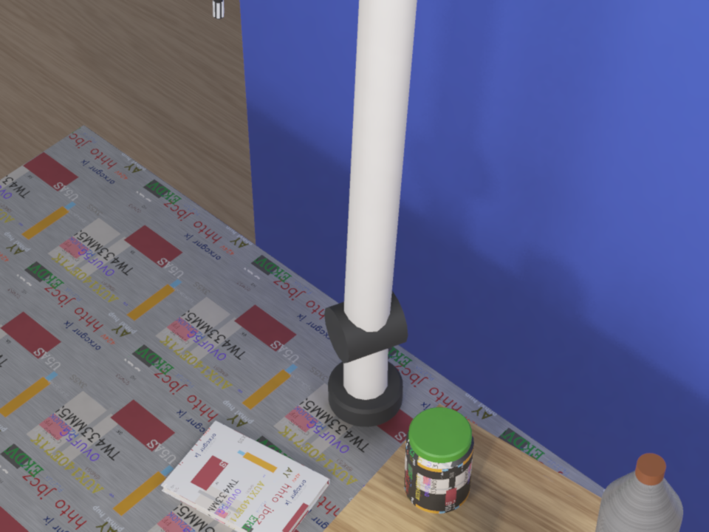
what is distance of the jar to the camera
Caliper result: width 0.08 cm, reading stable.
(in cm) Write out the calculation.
0.08 cm can't be right, so I'll go by the picture.
True size ≈ 8.0 cm
Edges: (405, 459), (472, 461)
Size in the image = √((472 − 405)² + (461 − 459)²) = 67 px
Focal length ≈ 1650 px
Depth = focal length × true size ÷ size in the image = 1650 × 8.0 ÷ 67 = 197.0 cm
